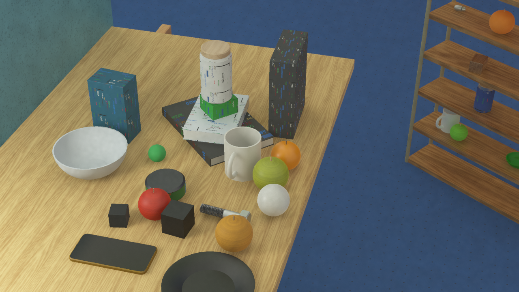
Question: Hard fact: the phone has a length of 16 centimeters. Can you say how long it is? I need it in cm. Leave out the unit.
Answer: 16

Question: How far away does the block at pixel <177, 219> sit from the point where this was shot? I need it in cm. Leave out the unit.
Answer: 158

